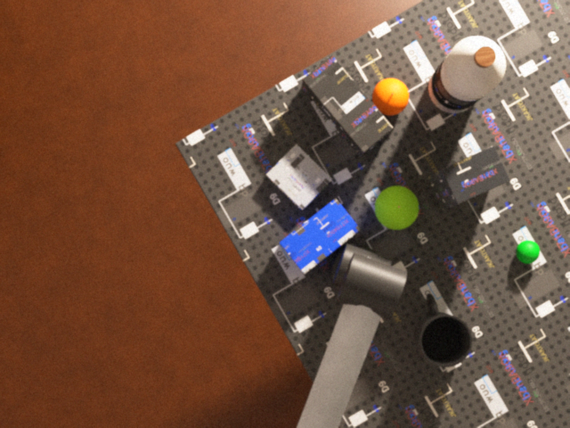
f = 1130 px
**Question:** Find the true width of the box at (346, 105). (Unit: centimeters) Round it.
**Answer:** The span of the box at (346, 105) from edge to edge is 8 centimetres.

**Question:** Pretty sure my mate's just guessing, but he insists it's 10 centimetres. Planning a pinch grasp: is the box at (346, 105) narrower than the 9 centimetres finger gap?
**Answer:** yep

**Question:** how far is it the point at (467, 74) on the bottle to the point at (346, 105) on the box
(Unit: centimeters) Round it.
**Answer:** As the crow flies, the point at (467, 74) on the bottle to the point at (346, 105) on the box is 25 centimetres.

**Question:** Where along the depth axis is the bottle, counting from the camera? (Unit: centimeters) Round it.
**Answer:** Relative to the camera, the bottle sits at a depth of 168 centimetres.

